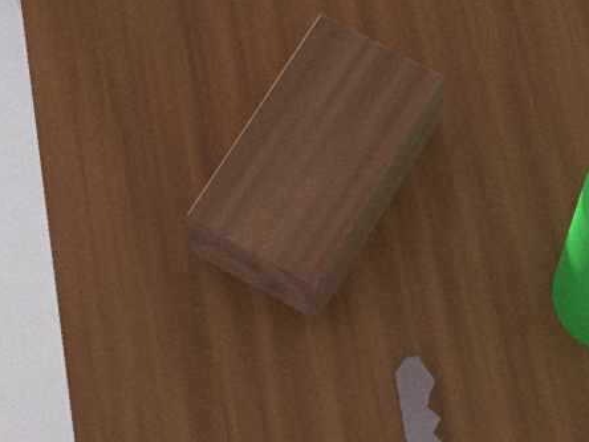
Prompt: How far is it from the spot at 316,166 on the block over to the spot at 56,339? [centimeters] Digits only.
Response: 66.7

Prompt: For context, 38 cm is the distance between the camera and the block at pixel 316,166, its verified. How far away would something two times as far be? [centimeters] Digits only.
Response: 76

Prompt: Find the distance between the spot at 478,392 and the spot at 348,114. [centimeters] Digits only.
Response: 6.9

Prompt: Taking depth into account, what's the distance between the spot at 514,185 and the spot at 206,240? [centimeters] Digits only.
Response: 7.5

